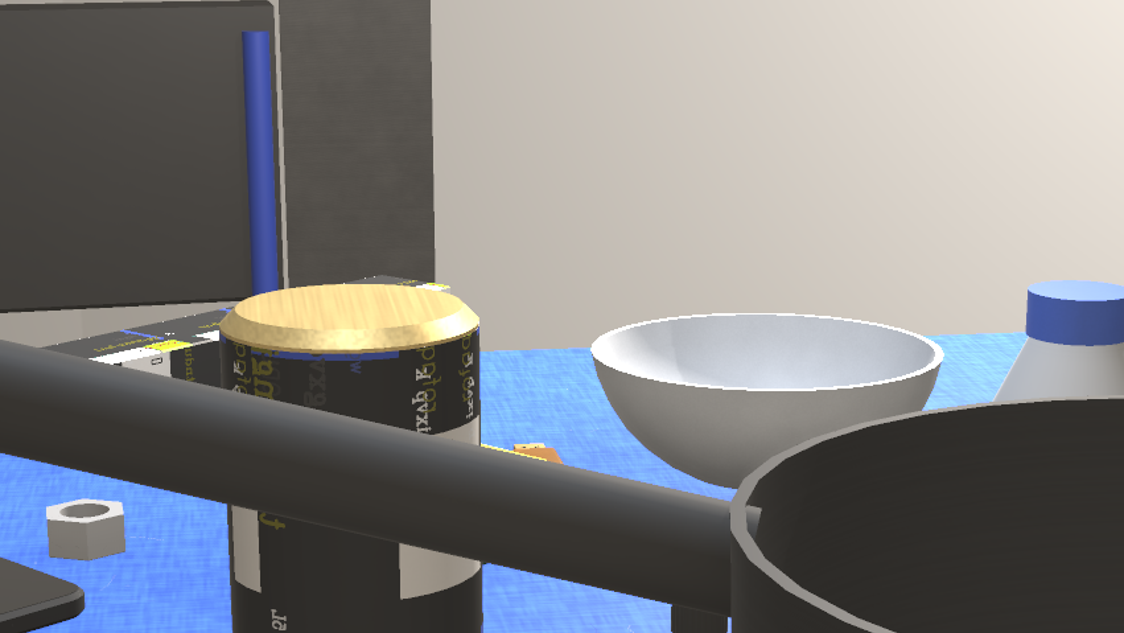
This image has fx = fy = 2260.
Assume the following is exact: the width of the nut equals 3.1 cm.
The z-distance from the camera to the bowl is 112.8 cm.
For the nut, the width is 3.1 cm.
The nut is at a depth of 92.9 cm.
